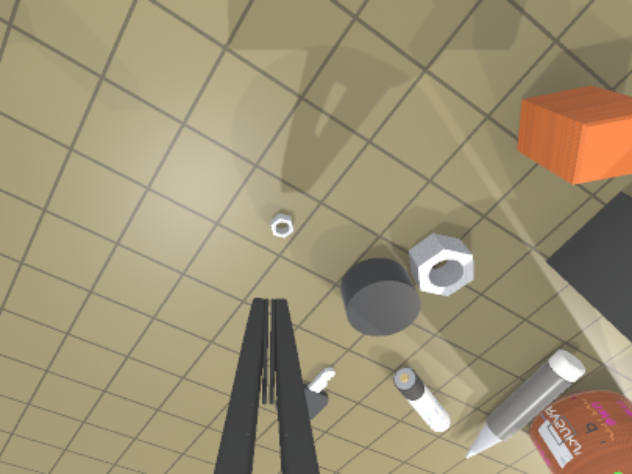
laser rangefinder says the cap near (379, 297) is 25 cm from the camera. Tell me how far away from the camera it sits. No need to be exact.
25 cm.

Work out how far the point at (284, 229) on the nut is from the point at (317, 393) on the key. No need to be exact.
Around 16 cm.

